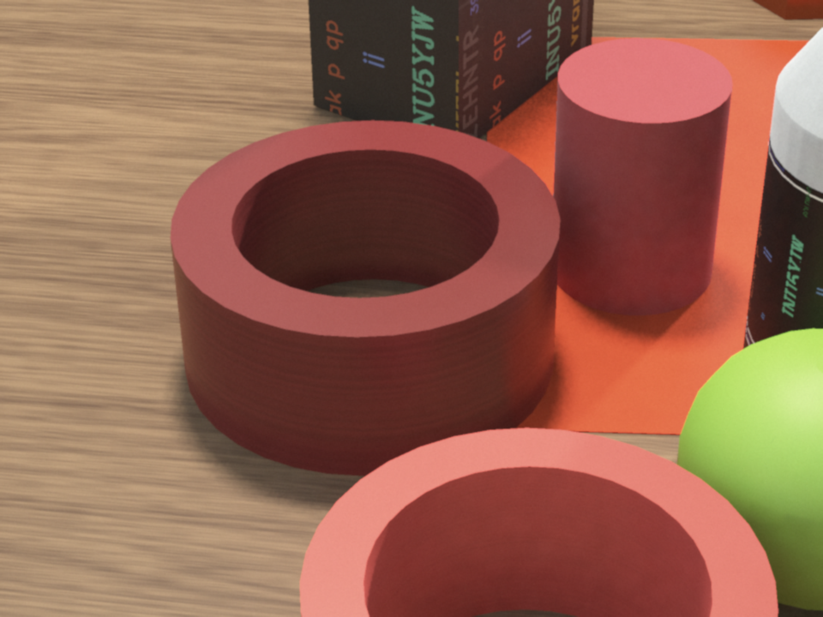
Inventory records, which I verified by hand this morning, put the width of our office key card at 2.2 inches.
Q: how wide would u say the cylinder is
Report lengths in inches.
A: 2 inches
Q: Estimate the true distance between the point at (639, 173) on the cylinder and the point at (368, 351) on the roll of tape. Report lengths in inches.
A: 4.2 inches
